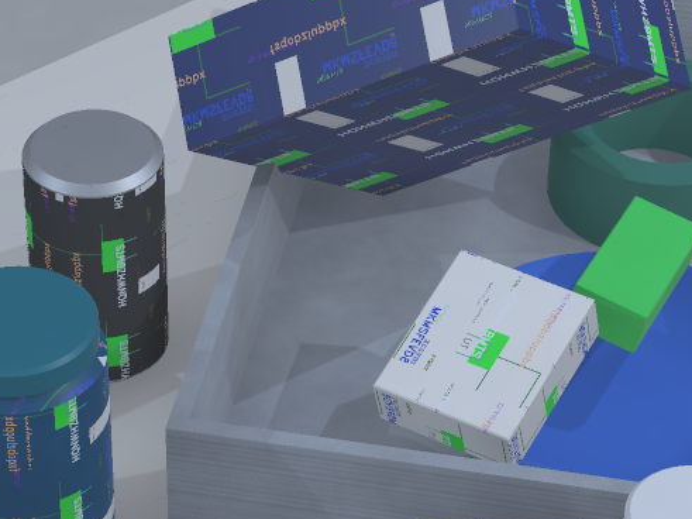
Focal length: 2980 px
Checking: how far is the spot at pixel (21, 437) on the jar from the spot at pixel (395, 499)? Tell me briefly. Close to 17 cm.
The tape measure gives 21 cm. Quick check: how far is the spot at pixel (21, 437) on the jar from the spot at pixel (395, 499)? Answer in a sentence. You said it's 21 cm.
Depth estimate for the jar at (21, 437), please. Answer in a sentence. That's 154 cm.
